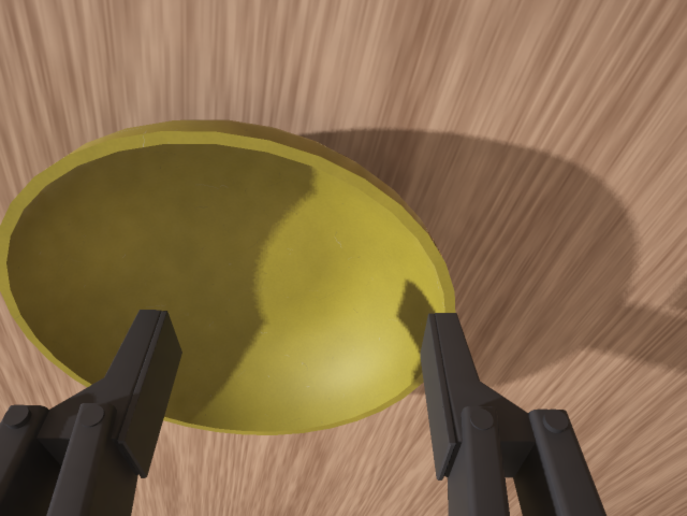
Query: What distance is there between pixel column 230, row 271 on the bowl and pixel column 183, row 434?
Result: 0.14 metres
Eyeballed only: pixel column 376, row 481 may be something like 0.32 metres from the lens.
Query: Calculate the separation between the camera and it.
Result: 0.31 metres
